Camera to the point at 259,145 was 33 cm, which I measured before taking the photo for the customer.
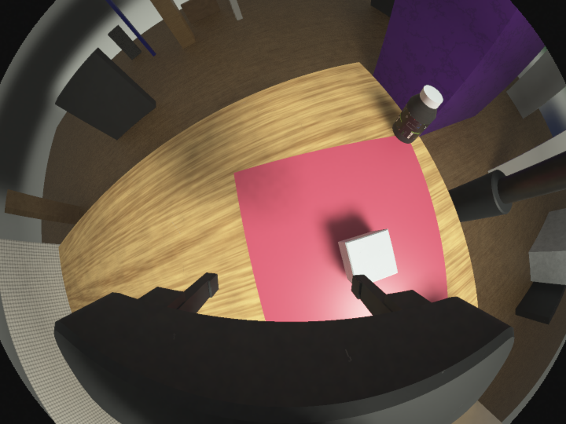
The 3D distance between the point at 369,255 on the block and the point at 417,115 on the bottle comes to 22 cm.
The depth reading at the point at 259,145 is 33 cm.
